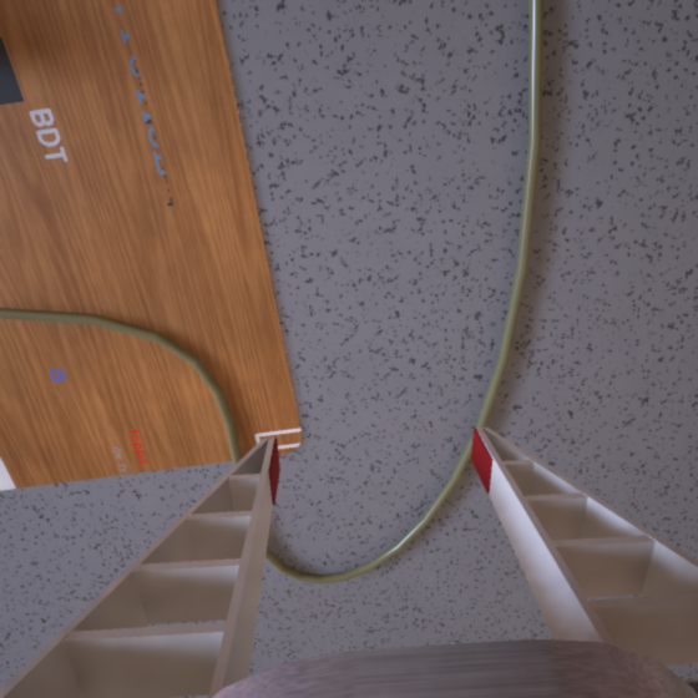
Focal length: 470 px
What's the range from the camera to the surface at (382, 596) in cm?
32.5 centimetres
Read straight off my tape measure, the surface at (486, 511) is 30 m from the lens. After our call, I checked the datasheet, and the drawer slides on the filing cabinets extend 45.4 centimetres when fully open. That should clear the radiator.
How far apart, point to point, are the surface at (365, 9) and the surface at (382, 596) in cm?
34.1 centimetres
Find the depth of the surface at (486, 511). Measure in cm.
That 30 m doesn't fit this picture. I'd estimate 30 centimetres.
